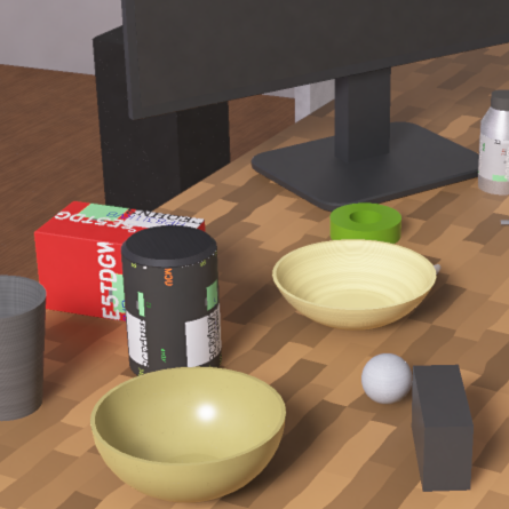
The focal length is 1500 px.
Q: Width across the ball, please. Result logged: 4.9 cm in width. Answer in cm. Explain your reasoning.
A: Actual size ≈ 4.9 cm (given)
So the width is 4.9 cm.
